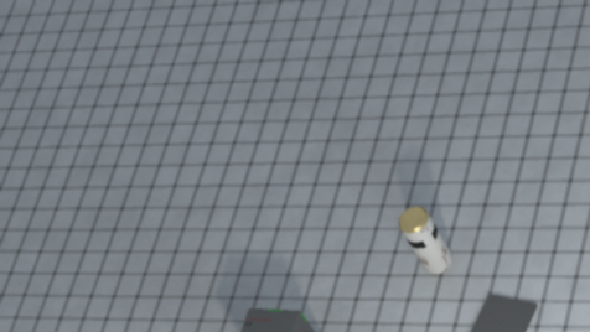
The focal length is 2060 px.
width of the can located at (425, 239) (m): 0.05
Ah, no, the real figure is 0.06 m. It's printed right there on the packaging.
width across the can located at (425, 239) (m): 0.06
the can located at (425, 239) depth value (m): 4.13
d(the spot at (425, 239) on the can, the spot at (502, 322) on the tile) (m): 0.23
